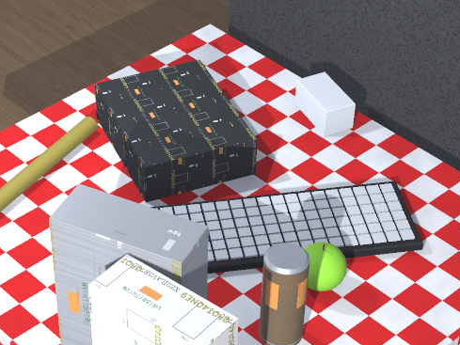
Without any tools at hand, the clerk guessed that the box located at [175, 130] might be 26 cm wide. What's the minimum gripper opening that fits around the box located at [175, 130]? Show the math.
Distance from the camera ≈ 178.4 cm
Endpoints: (112, 145), (237, 112)
Span in the image = √((237 - 112)² + (145 - 112)²) = 129 px
Focal length ≈ 1270 px
Real span = distance from the camera × span in the image / focal length = 178.4 × 129 / 1270 = 18.1 cm
